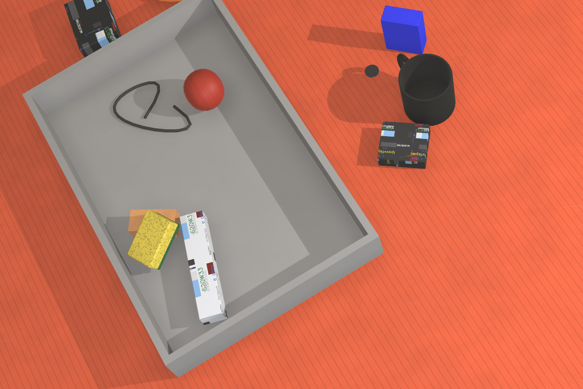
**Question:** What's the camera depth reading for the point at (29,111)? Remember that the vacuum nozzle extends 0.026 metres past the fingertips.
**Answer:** The point at (29,111) has a depth from the camera of 2.15 metres.

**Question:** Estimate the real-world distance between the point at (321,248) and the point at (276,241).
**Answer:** Measured in 3D, the distance from the point at (321,248) to the point at (276,241) is 0.08 metres.

